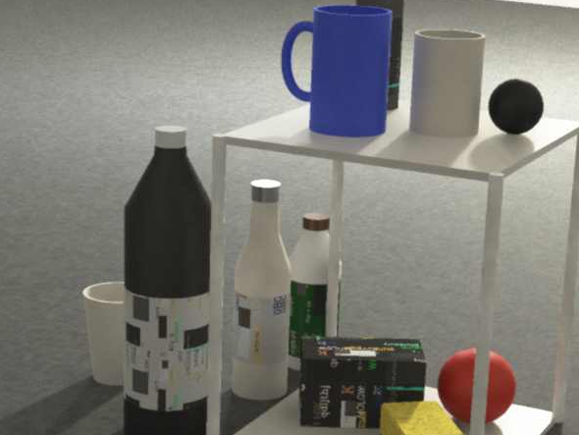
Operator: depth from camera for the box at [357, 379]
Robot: 1.51 m
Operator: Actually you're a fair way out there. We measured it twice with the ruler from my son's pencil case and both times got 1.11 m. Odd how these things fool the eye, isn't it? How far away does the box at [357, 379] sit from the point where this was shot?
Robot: 1.11 m
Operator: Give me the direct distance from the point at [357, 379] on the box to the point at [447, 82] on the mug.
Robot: 0.23 m
